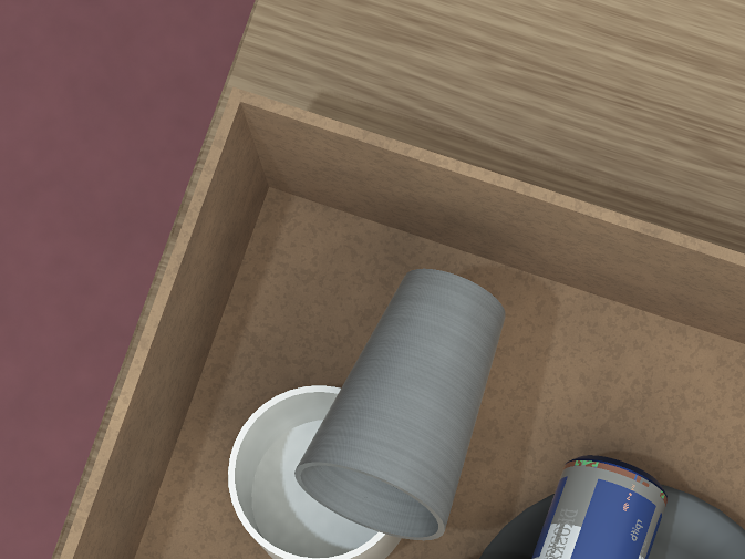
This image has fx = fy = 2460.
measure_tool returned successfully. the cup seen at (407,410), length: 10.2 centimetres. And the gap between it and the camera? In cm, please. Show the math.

True size: about 10.2 cm (as stated)
Edge pixels: (361, 524), (445, 272)
Apparent size = sqrt((445 - 361)^2 + (524 - 272)^2) = 266 px
Distance from the camera = focal length * true size / apparent size = 2460 * 10.2 / 266 = 94.3 cm
